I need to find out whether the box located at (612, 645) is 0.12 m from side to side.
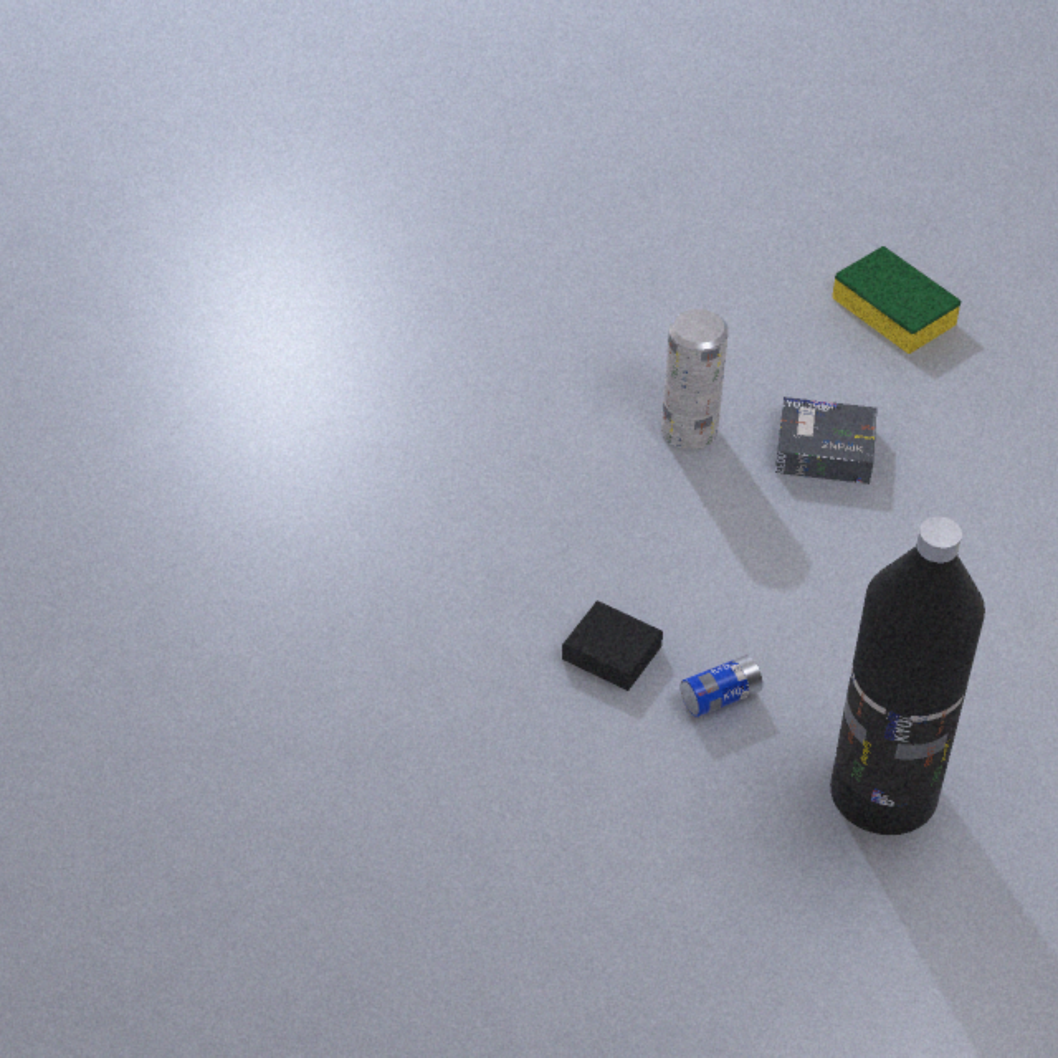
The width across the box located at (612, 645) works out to 0.07 m.
